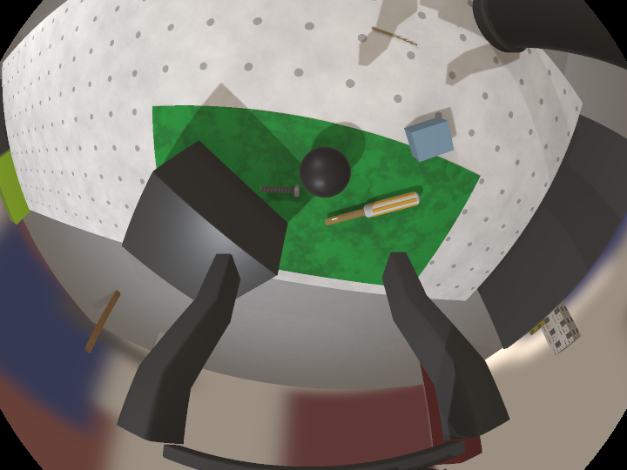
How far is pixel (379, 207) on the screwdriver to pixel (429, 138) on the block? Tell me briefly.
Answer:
108 mm or so.
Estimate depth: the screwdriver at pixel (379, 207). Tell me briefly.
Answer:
Estimated at 277 mm.
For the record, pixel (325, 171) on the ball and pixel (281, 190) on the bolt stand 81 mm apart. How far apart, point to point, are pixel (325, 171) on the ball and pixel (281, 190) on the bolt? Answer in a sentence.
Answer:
It comes to 81 mm.
